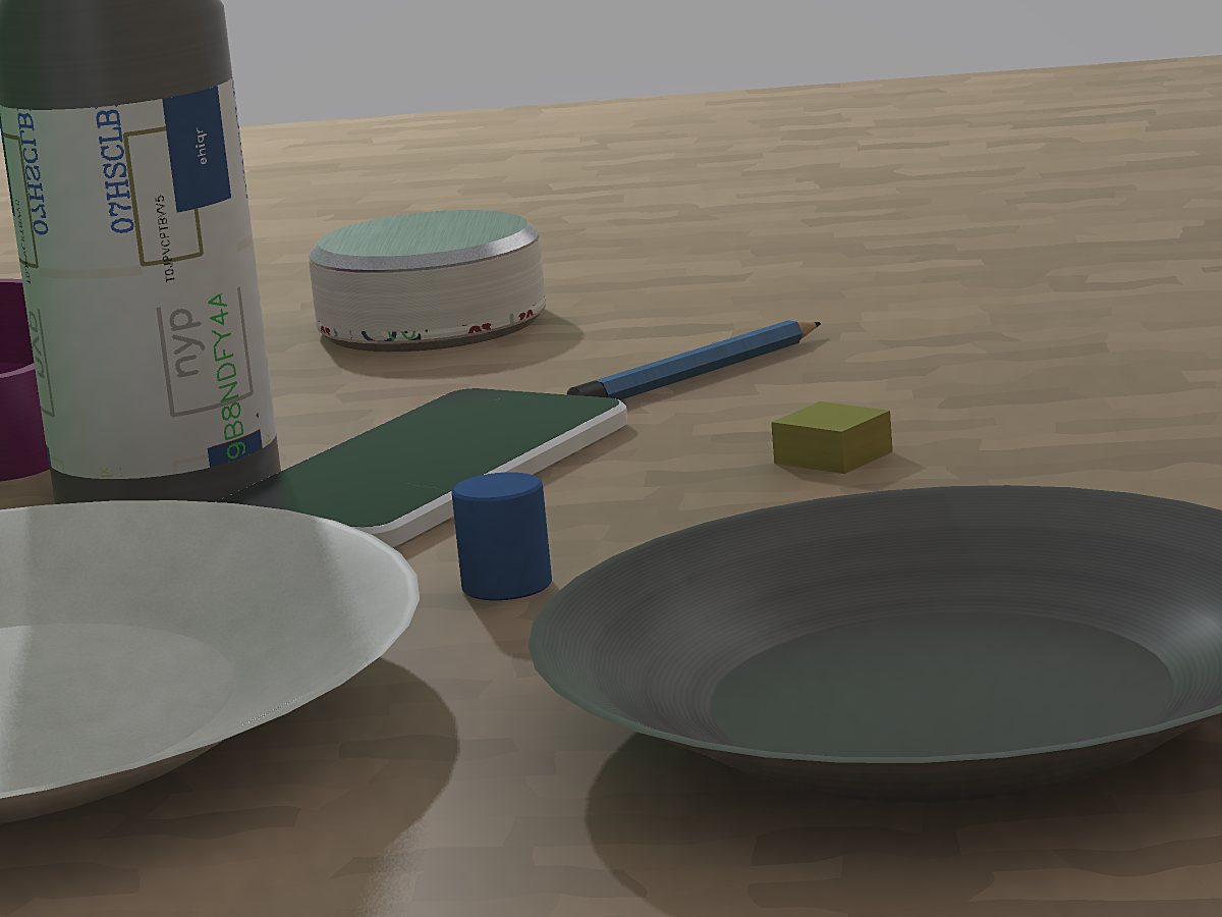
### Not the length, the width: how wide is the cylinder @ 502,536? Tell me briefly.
Something like 24 mm.

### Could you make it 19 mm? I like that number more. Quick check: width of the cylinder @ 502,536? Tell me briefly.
Just about 24 mm.

